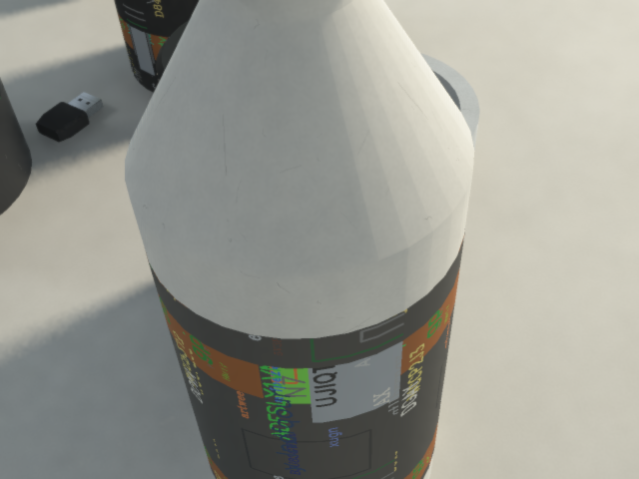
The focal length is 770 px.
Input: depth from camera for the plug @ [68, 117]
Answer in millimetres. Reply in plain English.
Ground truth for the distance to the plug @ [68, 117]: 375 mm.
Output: The camera sees the plug @ [68, 117] at a depth of 375 mm.
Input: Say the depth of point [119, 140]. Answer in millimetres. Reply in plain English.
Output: The camera is separated from point [119, 140] by 374 mm.
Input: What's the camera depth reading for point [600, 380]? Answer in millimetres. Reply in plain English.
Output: Along the camera's viewing axis, point [600, 380] is 270 mm out.
